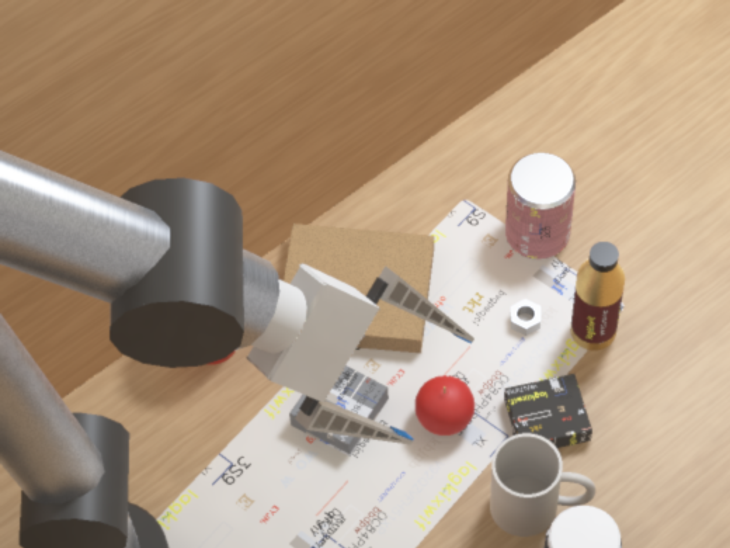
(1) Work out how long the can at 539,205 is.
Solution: 0.4 ft.
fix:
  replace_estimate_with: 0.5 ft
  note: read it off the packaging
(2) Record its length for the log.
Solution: 0.5 ft.
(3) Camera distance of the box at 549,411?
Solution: 7.9 ft.
